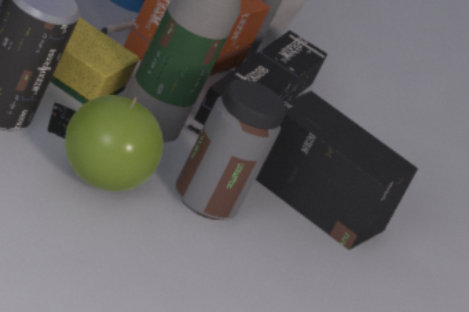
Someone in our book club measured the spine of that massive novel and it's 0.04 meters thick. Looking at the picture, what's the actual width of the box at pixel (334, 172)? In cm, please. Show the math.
Depth ≈ 237.1 cm
Endpoints: (279, 133), (392, 215)
Span in pixels = √((392 − 279)² + (215 − 133)²) = 140 px
Focal length ≈ 2660 px
Real span = depth × span in pixels ÷ focal length = 237.1 × 140 ÷ 2660 = 12.5 cm
